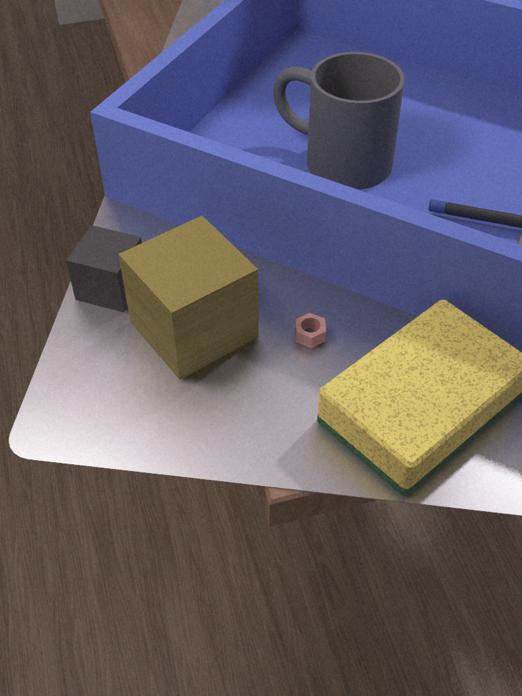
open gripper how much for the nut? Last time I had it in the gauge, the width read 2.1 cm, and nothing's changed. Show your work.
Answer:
Real size = 2.1 cm, as given
There's nothing to calculate: the width is 2.1 cm.
